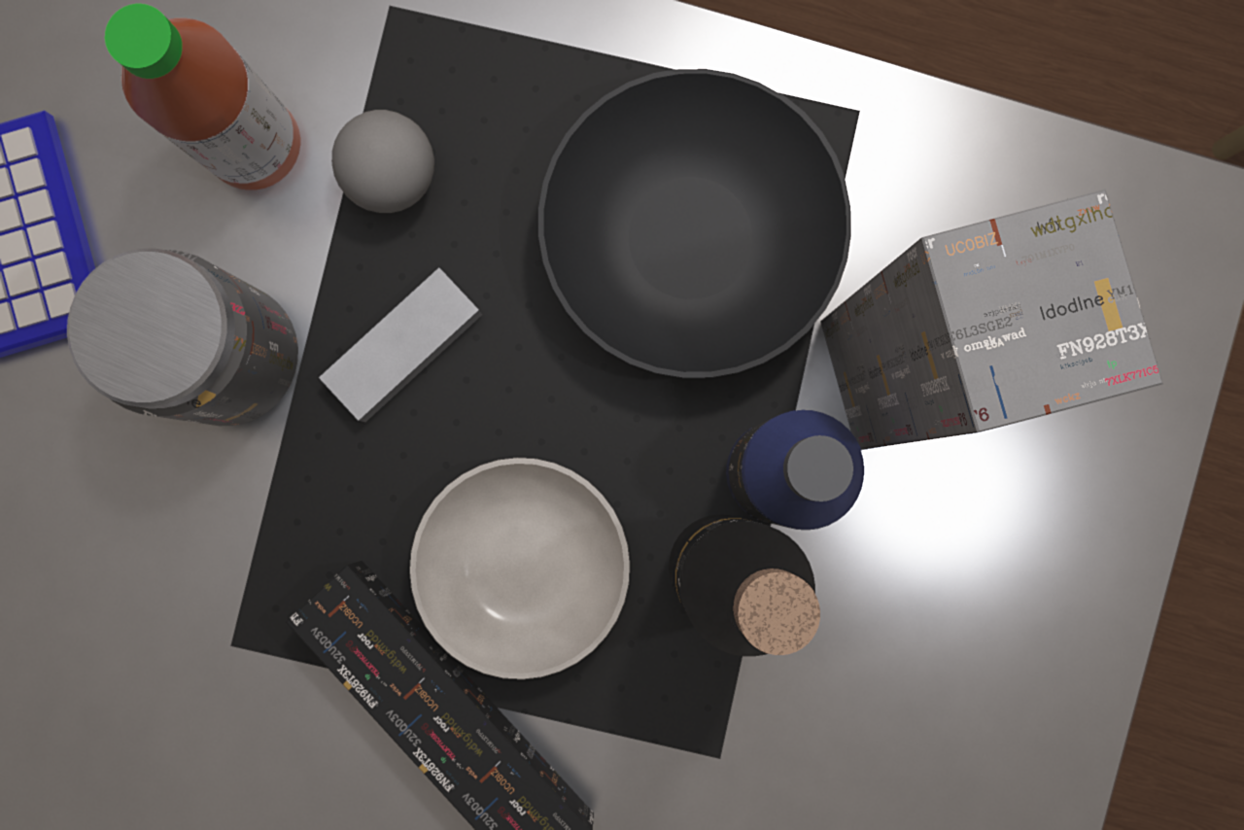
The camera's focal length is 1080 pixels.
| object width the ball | 5.5 cm |
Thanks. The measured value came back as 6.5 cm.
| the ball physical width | 6.5 cm |
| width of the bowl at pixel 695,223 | 20.3 cm |
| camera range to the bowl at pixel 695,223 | 74.9 cm |
